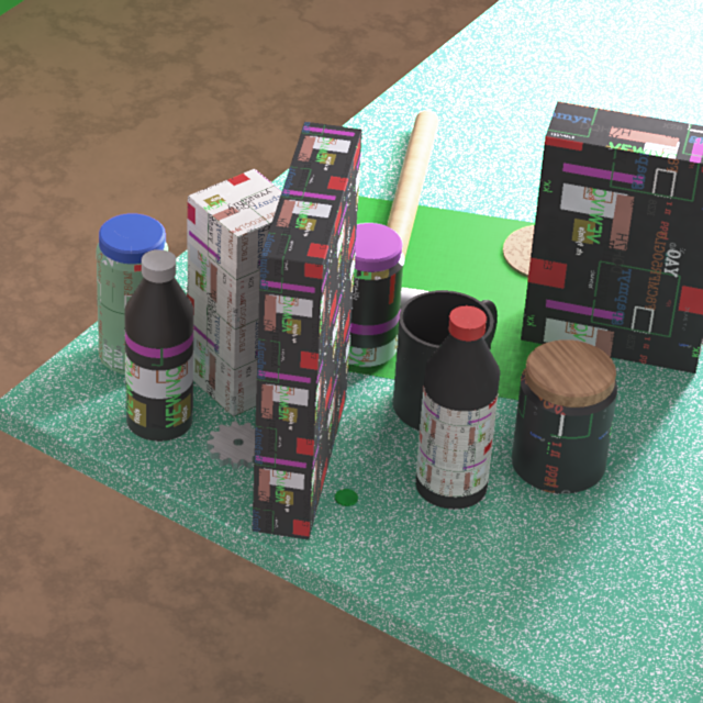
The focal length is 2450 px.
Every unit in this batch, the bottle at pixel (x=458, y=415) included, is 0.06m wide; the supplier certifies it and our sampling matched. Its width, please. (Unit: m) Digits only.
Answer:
0.06
